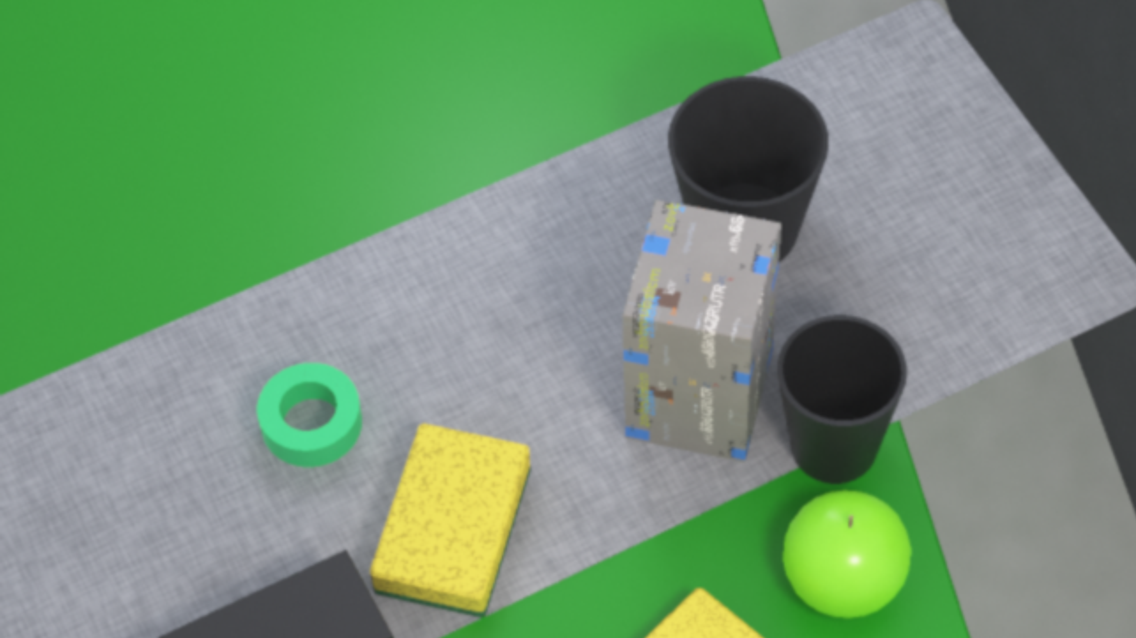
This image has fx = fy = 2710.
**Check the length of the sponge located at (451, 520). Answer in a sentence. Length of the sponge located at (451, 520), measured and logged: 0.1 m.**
The span of the sponge located at (451, 520) along its longest direction is 0.1 m.

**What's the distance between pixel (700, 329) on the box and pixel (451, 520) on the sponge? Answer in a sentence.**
A straight line from pixel (700, 329) on the box to pixel (451, 520) on the sponge would be 0.18 m long.

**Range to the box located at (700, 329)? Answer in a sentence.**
Measured from the camera, the box located at (700, 329) is 1.4 m away.

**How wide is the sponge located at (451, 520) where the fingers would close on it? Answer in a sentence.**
The span of the sponge located at (451, 520) from edge to edge is 0.07 m.

